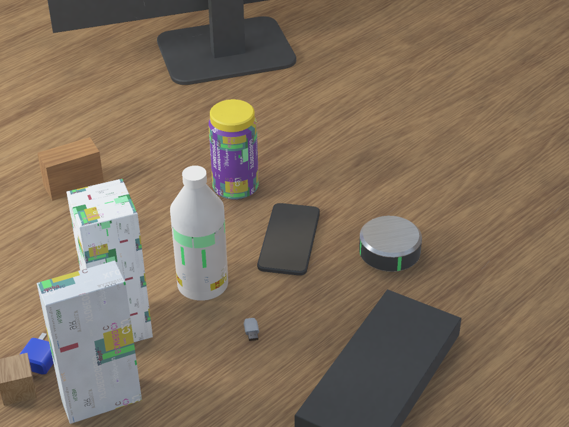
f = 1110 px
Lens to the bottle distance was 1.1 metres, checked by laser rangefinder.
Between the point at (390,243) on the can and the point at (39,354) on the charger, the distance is 0.4 metres.
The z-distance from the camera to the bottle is 1.1 metres.
